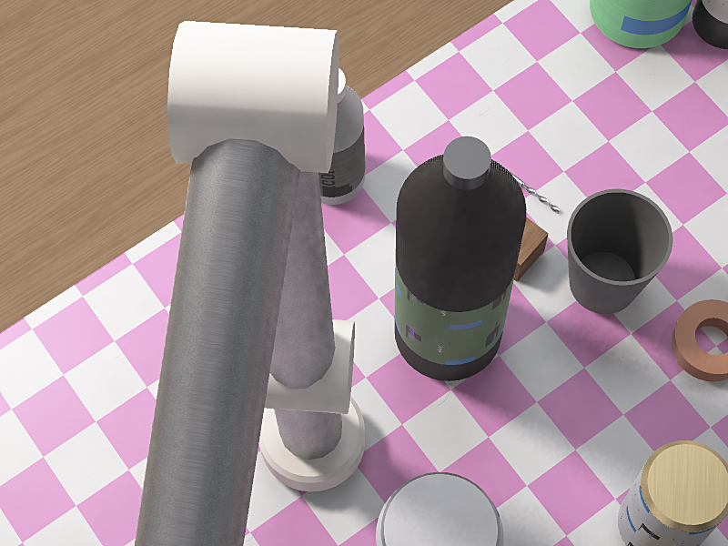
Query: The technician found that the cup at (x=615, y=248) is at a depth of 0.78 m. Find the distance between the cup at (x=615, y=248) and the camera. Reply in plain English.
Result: The distance from the camera to the cup at (x=615, y=248) is 0.78 m.
